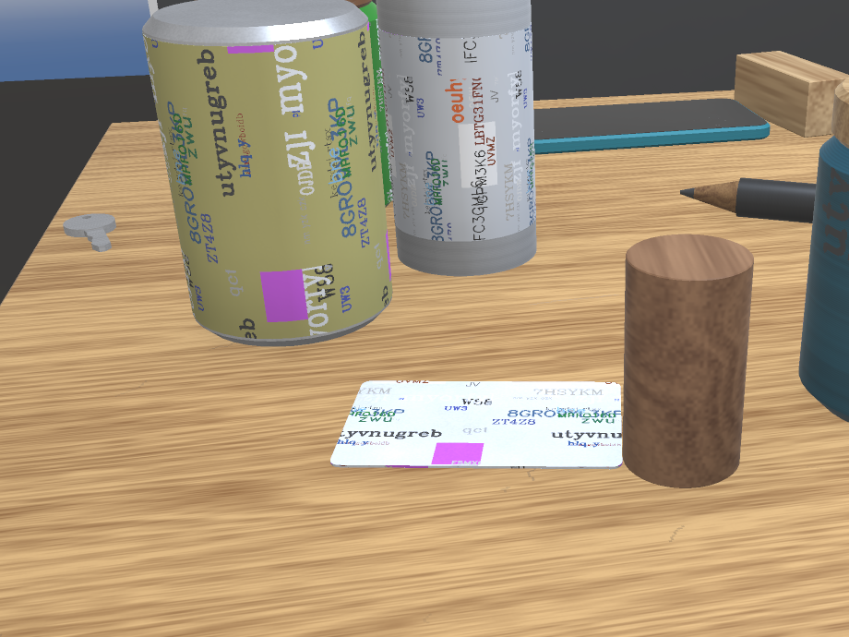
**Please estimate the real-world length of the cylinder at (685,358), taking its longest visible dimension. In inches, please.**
Approximately 2.8 inches.

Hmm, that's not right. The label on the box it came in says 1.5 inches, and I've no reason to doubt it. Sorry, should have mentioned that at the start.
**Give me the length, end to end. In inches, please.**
1.5 inches.

